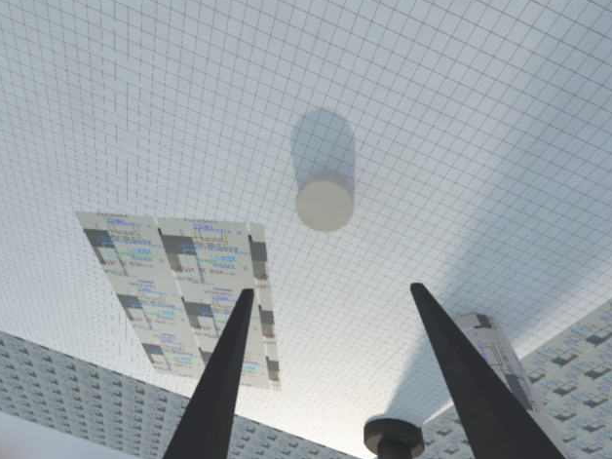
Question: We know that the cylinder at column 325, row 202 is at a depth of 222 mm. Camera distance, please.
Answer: 222 mm

